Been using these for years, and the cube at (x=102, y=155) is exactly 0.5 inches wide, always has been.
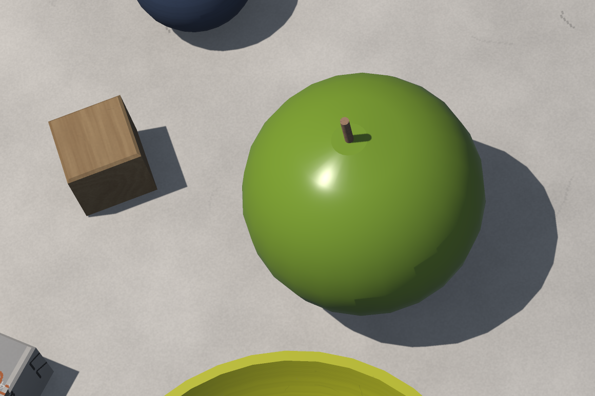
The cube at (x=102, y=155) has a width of 0.5 inches.
